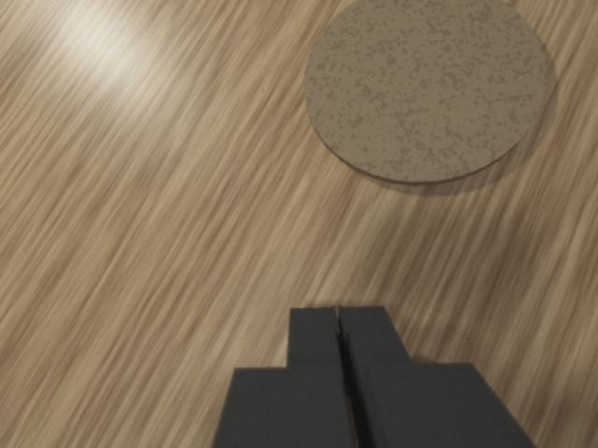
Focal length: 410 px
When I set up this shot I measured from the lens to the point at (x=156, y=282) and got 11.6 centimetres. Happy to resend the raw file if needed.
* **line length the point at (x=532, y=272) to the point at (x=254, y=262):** 7 centimetres
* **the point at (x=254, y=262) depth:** 11.2 centimetres
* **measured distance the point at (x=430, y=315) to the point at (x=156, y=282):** 7.5 centimetres
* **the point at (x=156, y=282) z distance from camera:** 11.6 centimetres
